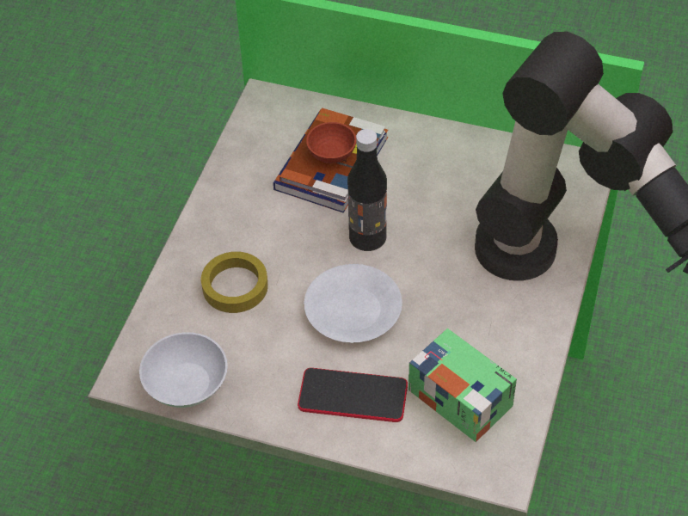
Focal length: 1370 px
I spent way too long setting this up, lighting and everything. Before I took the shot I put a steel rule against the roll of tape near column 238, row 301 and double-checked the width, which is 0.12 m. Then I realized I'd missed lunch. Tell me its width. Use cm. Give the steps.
Real size = 12.0 cm (given)
Answer: 12.0 cm
